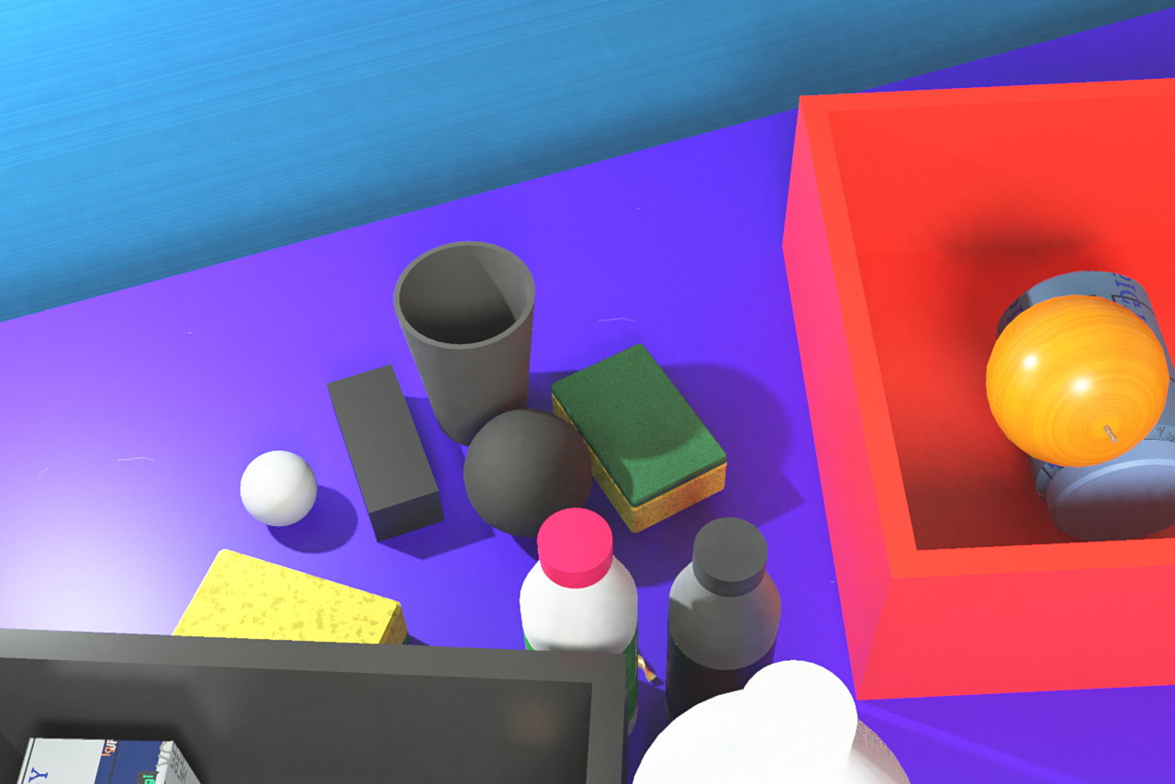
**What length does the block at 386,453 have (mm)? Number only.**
94

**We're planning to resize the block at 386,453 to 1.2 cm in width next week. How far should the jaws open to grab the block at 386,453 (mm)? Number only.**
38

